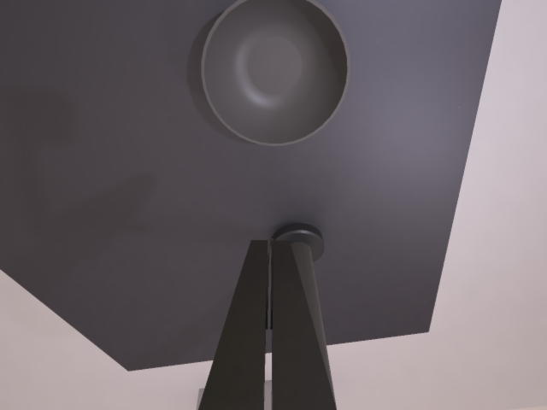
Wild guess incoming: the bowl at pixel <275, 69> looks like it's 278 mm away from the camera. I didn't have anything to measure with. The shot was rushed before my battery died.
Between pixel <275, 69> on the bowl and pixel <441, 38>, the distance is 181 mm.
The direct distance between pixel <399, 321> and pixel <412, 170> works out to 422 mm.
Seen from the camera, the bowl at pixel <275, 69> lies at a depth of 335 mm.
